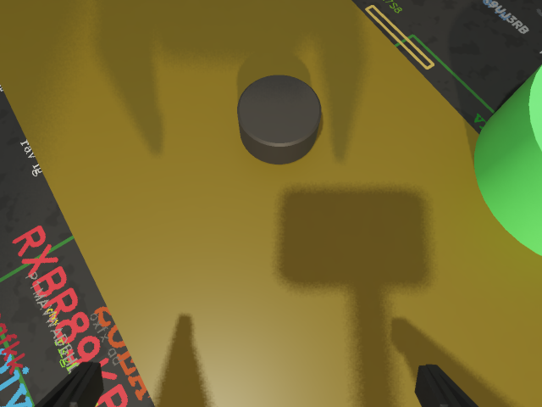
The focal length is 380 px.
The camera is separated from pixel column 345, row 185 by 20.7 centimeters.
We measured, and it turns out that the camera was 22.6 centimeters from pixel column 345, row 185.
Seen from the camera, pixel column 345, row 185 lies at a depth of 22.6 centimeters.
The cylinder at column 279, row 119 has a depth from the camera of 21.3 centimeters.
